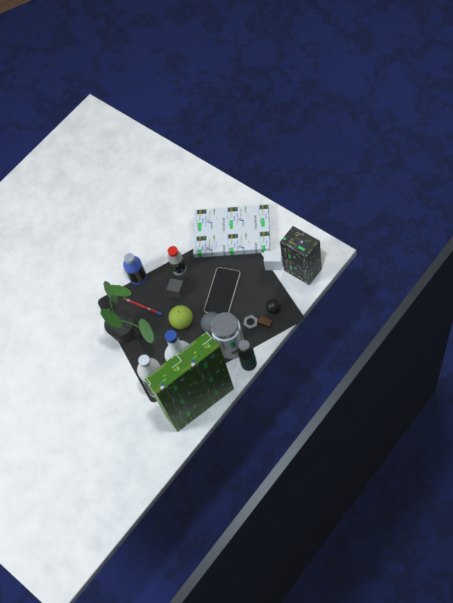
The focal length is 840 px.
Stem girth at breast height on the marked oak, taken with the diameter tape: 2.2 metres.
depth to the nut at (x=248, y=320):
2.4 metres.
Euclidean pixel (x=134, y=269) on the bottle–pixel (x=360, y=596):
1.3 metres.
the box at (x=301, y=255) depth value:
2.3 metres.
